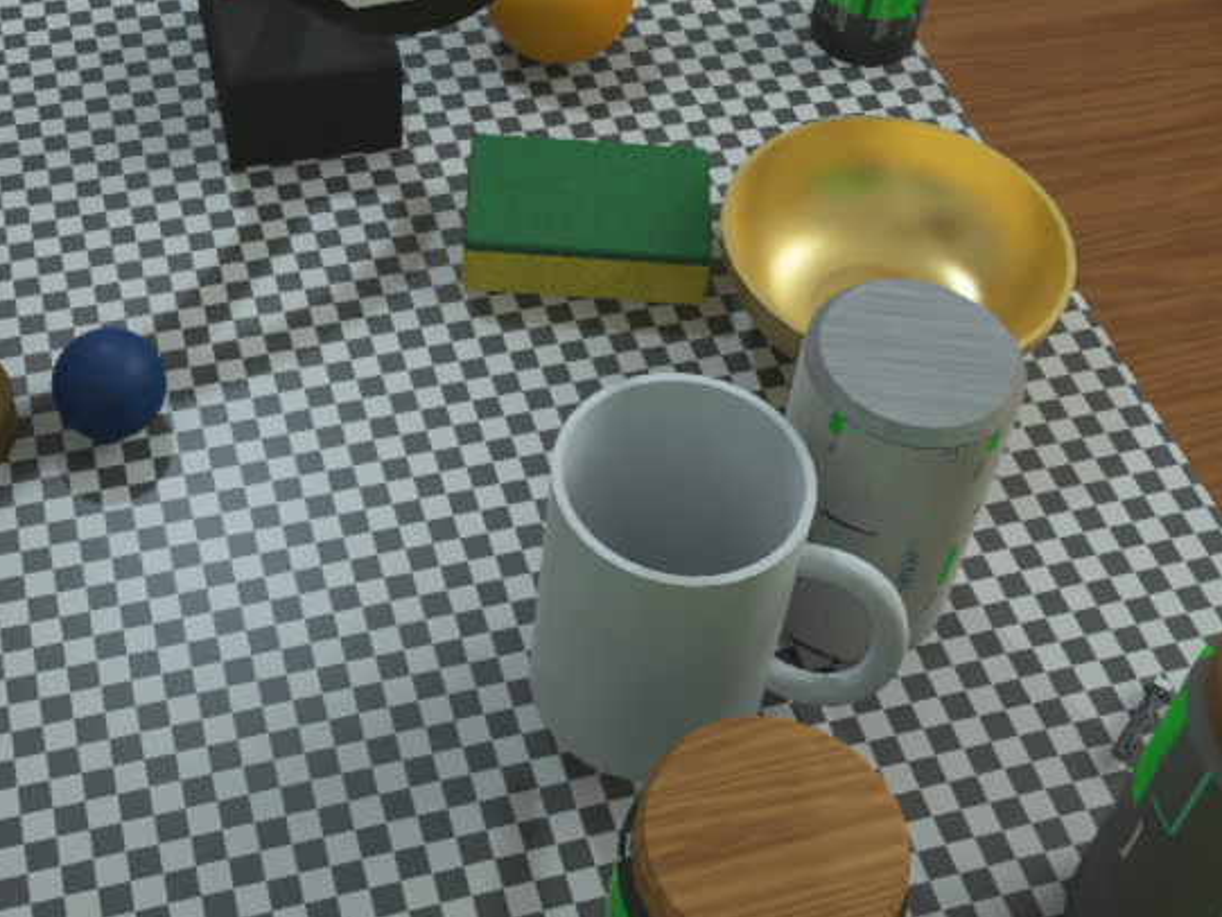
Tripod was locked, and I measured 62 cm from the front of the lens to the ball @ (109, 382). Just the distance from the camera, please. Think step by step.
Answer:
Depth = 62.0 cm (from the question)
So the depth is 62.0 cm.
